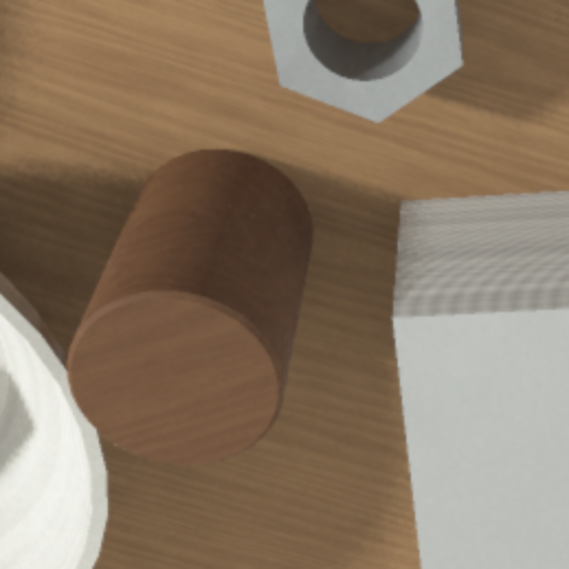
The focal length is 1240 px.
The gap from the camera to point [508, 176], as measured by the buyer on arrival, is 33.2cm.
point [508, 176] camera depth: 33.2cm
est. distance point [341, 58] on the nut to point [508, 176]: 6.1cm
